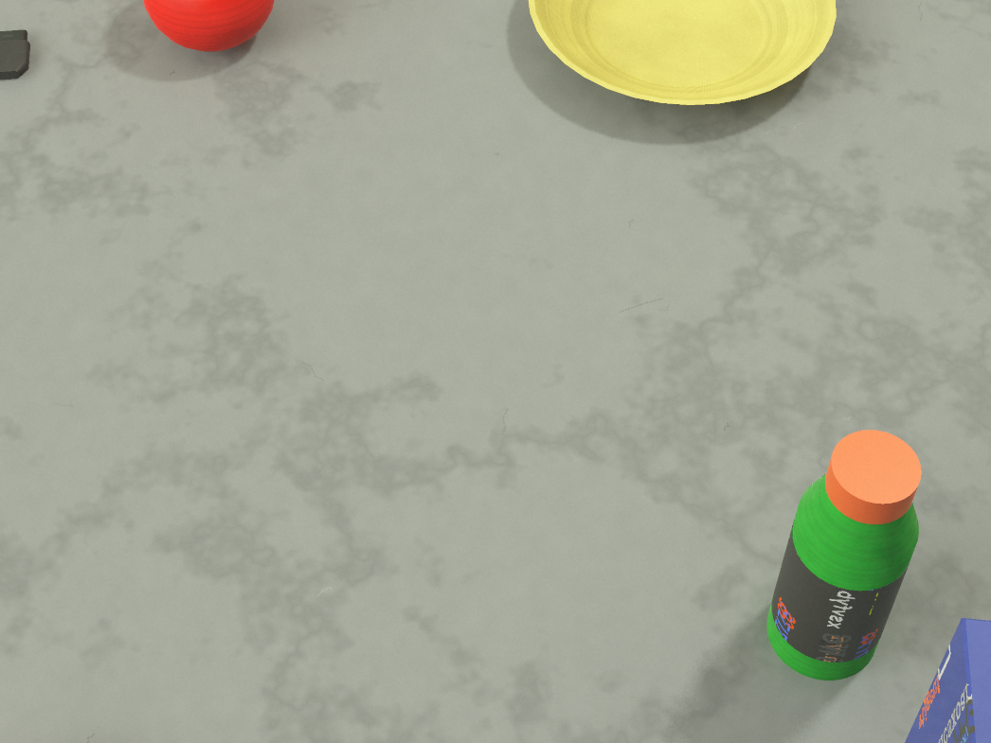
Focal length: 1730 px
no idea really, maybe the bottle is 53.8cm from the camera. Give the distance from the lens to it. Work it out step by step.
True span ≈ 4.1 cm
Edges: (790, 533), (904, 575)
Apparent span = √((904 - 790)² + (575 - 533)²) = 121 px
Distance from the camera = focal length × true span / apparent span = 1730 × 4.1 / 121 = 58.6 cm
